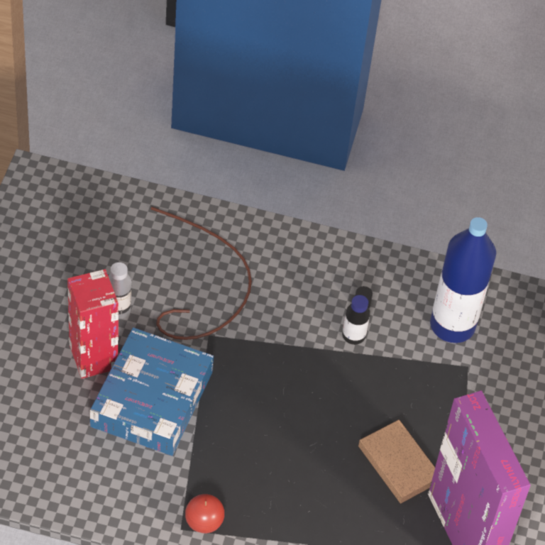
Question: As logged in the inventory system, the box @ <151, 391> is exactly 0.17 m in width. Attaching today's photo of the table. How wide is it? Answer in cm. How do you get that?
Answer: Physical size ≈ 17.0 cm (from the question)
So the width is 17.0 cm.
